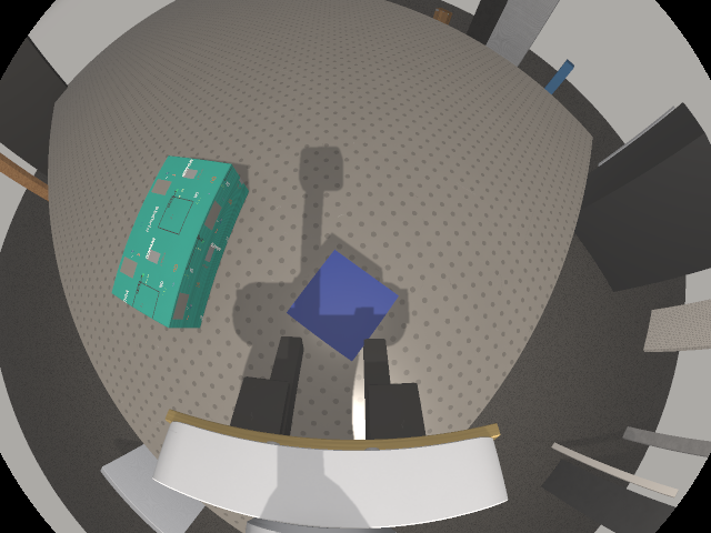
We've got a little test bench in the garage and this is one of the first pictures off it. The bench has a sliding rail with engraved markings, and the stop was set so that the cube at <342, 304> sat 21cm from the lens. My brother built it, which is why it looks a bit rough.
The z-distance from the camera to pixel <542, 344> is 152.5cm.
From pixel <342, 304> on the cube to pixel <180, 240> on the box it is 18cm.
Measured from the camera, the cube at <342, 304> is 21cm away.
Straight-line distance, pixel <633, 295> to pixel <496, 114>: 357.3cm.
